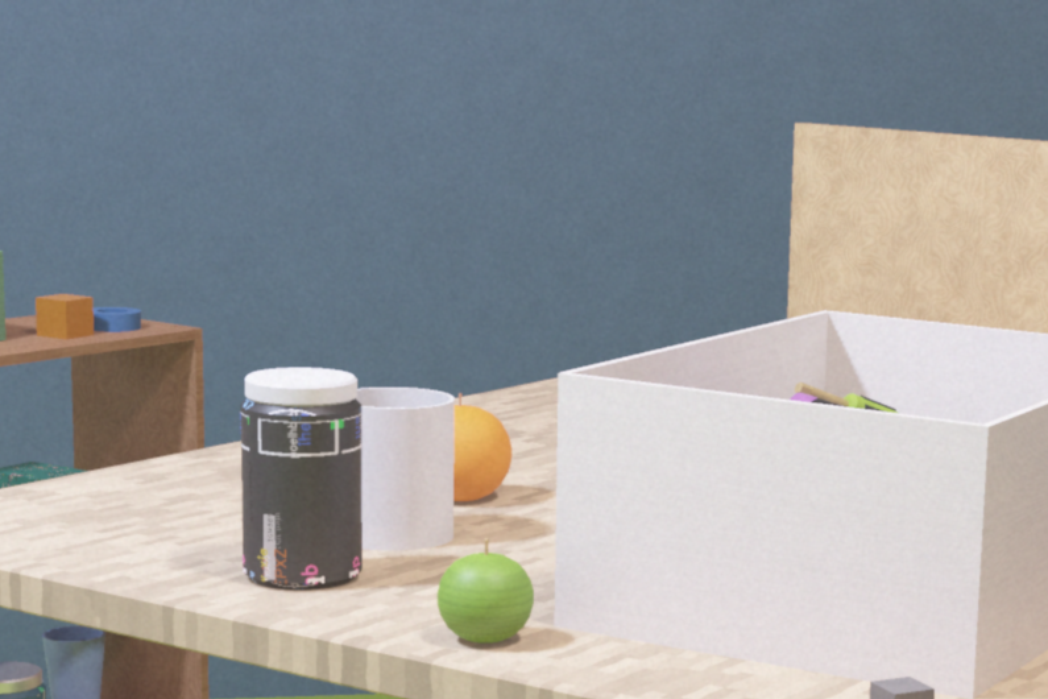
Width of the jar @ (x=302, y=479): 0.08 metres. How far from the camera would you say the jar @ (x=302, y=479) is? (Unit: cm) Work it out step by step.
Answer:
Real size ≈ 8.0 cm (your figure)
Endpoints: (241, 478), (361, 478)
Size in the image = 361 − 241 = 120 px
Focal length ≈ 2350 px
Distance = focal length × real size / size in the image = 2350 × 8.0 / 120 = 156.7 cm
